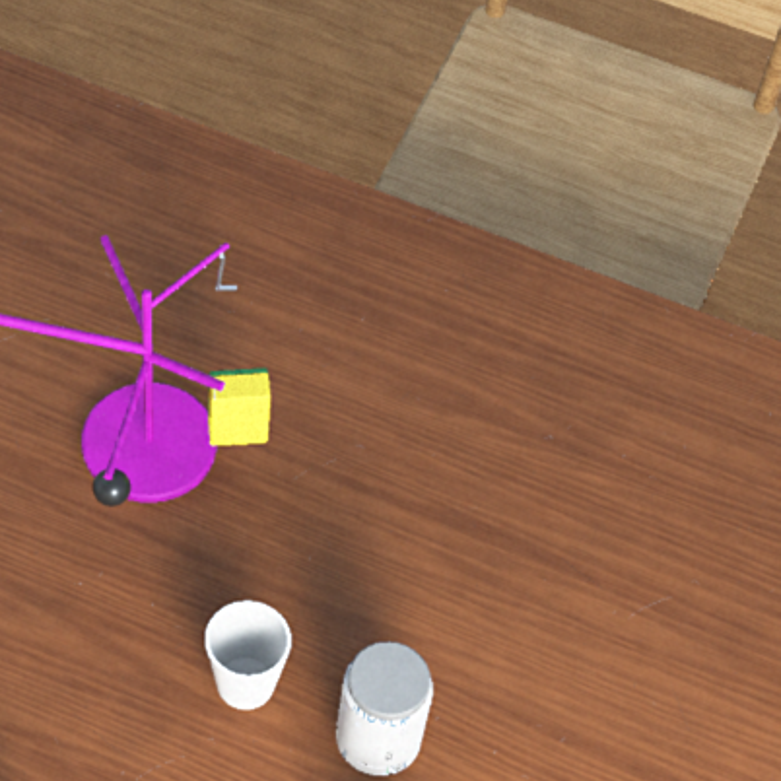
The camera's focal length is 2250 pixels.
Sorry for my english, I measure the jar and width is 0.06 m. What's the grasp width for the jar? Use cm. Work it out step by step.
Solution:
Actual size ≈ 6.0 cm (your figure)
No estimate is needed, so the answer is 6.0 cm.
